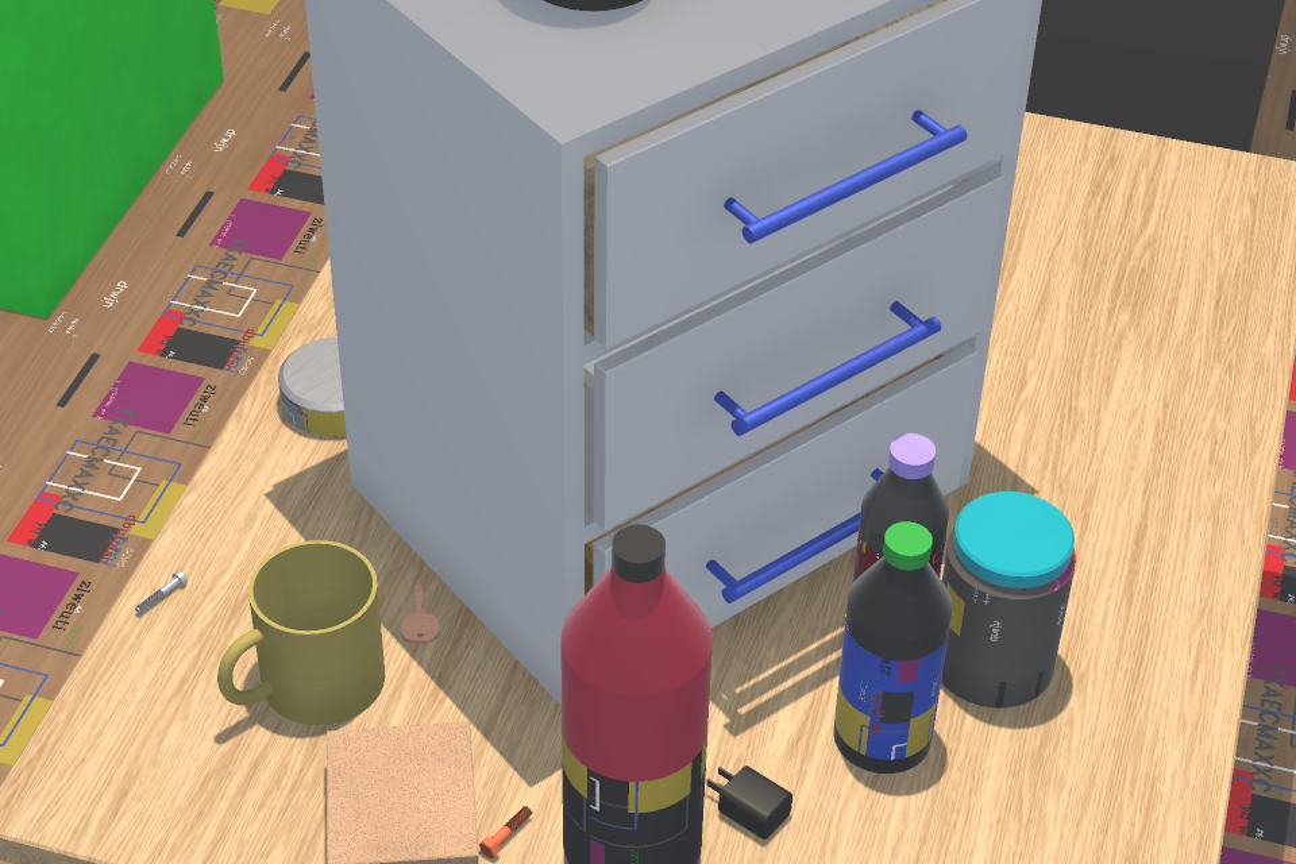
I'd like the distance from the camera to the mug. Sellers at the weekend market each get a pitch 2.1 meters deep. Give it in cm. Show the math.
Real size ≈ 9.6 cm
Edges: (252, 613), (382, 652)
Apparent size = √((382 - 252)² + (652 - 613)²) = 136 px
Focal length ≈ 2400 px
Distance = focal length · real size / apparent size = 2400 · 9.6 / 136 = 169.4 cm
